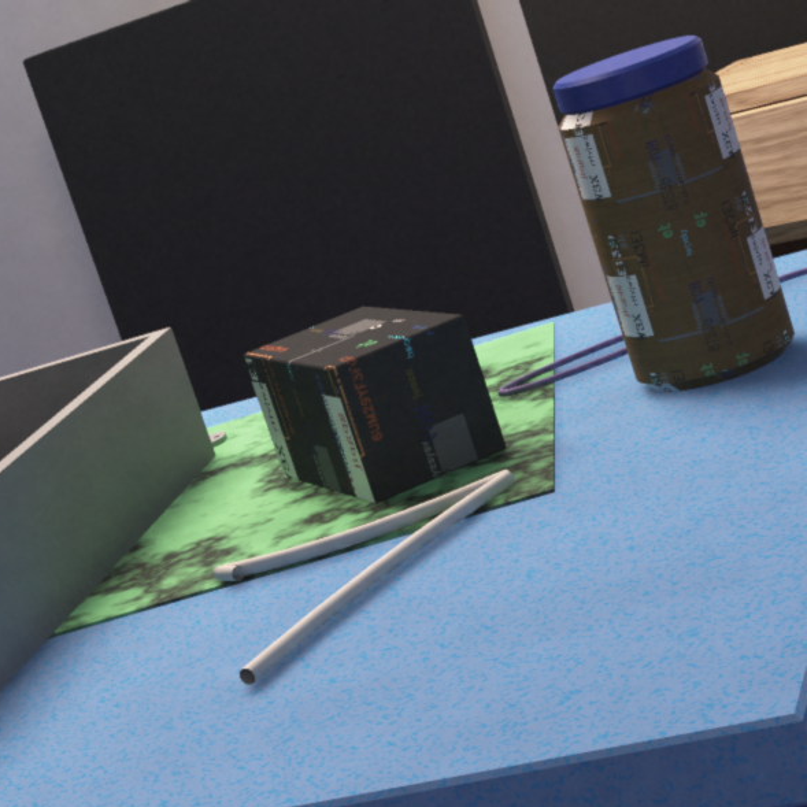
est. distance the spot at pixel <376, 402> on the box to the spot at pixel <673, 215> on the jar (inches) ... 6
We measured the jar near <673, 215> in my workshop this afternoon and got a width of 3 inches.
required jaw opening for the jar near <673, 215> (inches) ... 3
